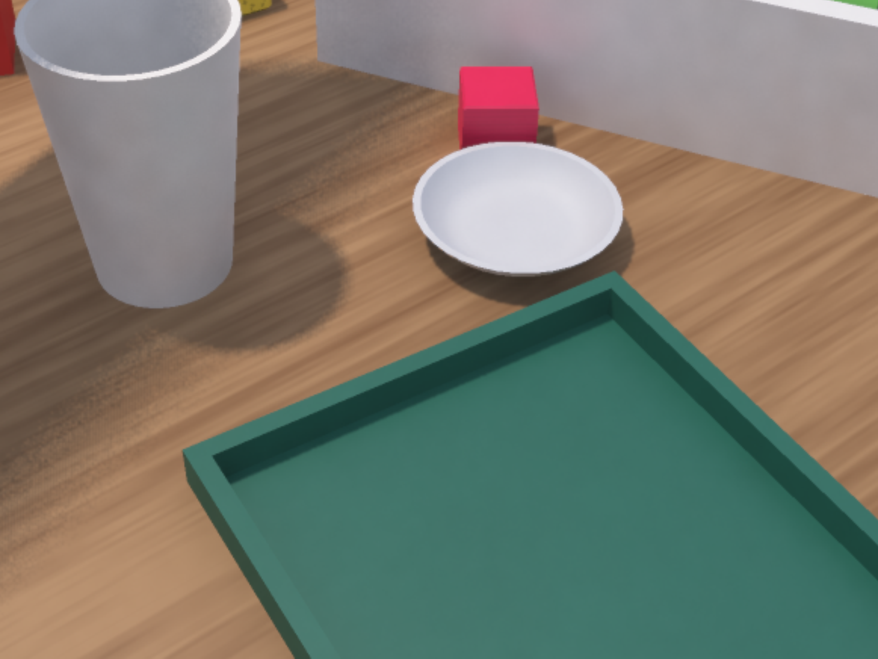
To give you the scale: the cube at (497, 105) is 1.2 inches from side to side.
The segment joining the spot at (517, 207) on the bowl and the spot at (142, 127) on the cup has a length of 6.2 inches.
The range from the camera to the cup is 16.4 inches.
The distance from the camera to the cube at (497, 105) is 20.4 inches.
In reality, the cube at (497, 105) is 1.2 inches wide.
